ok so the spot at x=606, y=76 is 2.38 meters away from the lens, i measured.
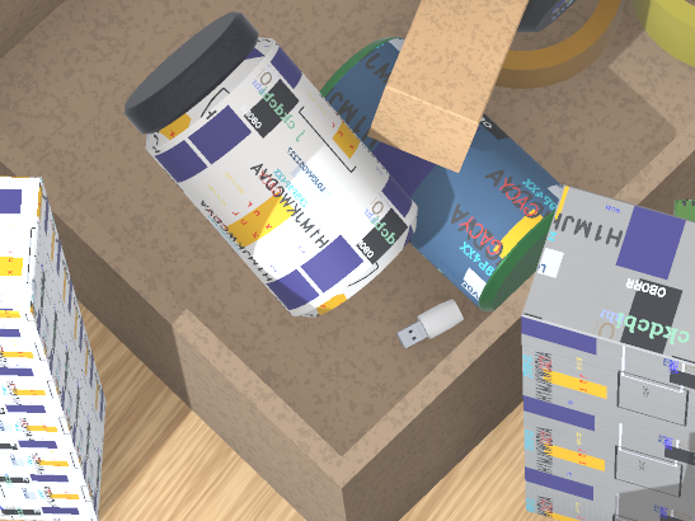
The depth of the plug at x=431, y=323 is 2.33 meters.
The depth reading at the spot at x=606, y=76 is 2.38 meters.
